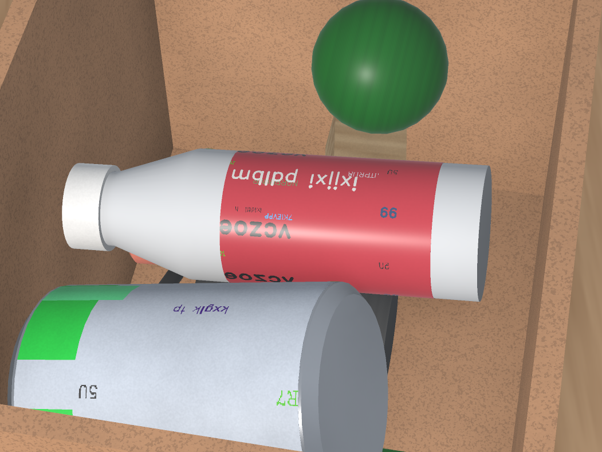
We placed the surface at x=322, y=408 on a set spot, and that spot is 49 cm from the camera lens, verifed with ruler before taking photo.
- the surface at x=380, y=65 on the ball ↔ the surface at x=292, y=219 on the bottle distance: 14 cm.
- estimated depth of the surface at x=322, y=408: 49 cm.
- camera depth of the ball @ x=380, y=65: 64 cm.
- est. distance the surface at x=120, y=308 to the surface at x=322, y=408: 8 cm.
